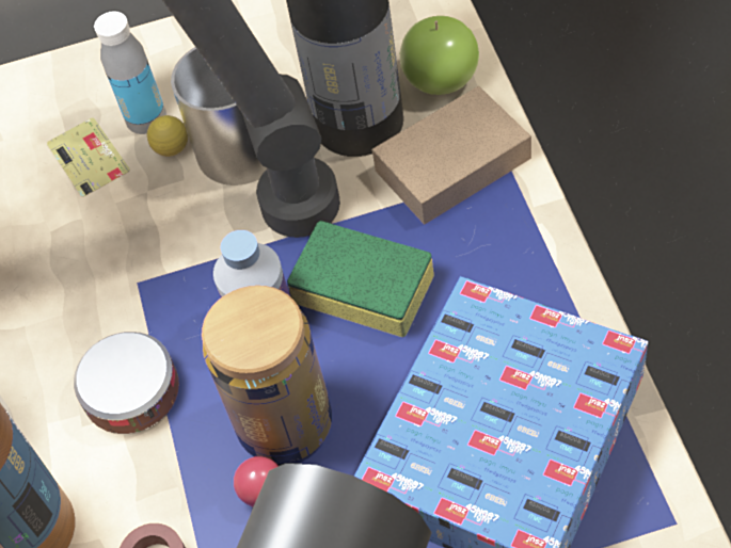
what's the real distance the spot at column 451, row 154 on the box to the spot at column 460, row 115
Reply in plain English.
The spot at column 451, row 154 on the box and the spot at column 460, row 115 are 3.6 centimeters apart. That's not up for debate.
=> From what you told me, 3.6 centimeters.
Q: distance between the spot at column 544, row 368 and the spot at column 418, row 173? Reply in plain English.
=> It comes to 19 centimeters.
